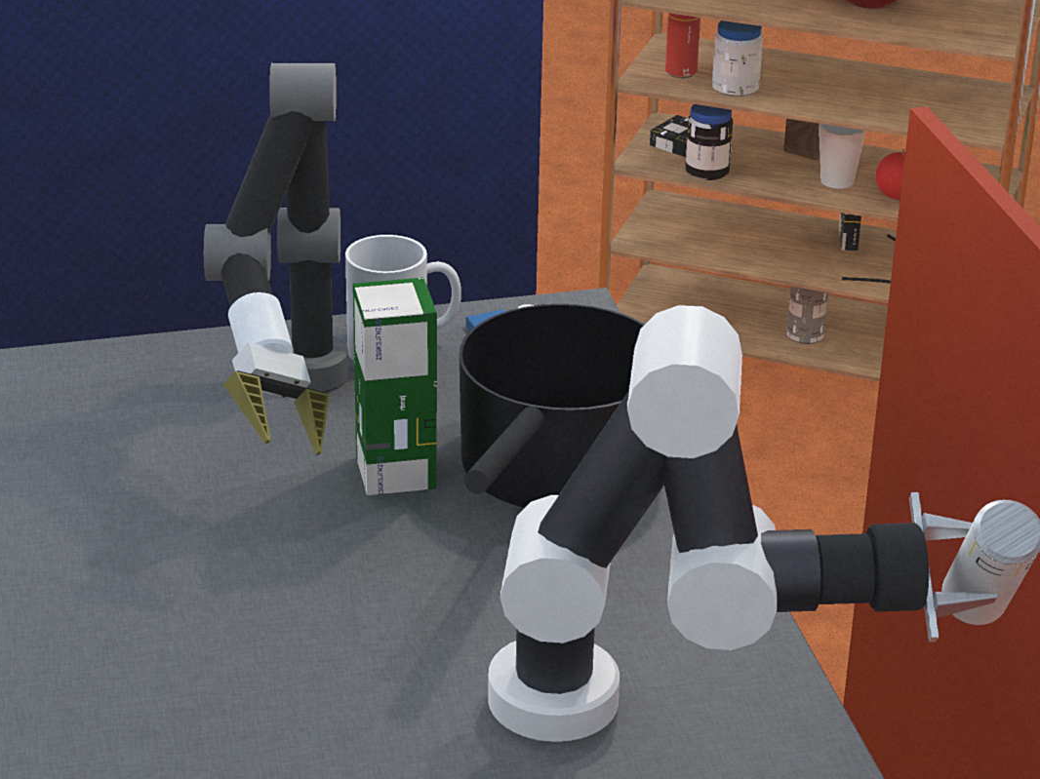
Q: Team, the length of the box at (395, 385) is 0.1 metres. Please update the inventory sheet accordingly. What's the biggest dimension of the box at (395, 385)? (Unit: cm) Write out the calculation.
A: Physical size = 10.0 cm (from the question)
There's nothing to calculate: the length is 10.0 cm.
